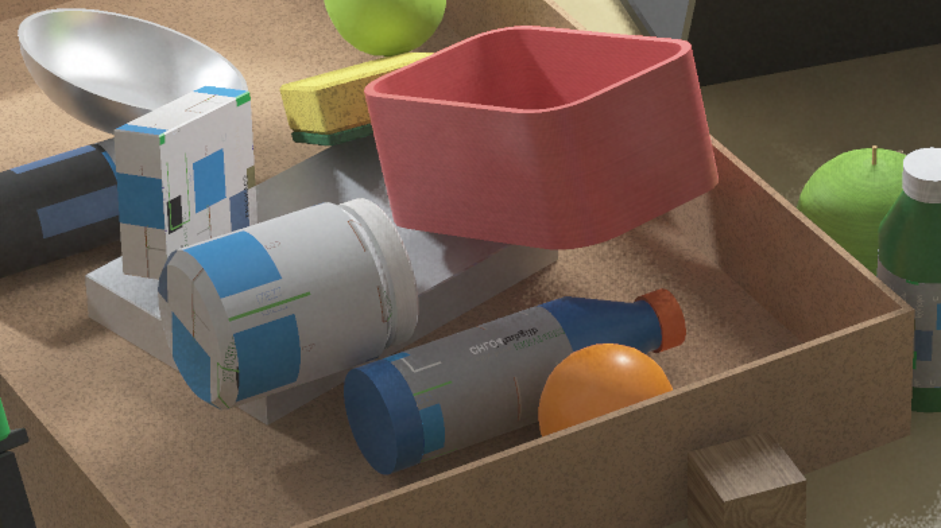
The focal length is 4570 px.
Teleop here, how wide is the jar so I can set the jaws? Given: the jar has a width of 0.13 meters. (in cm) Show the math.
Actual size ≈ 13.0 cm (your figure)
So the width is 13.0 cm.
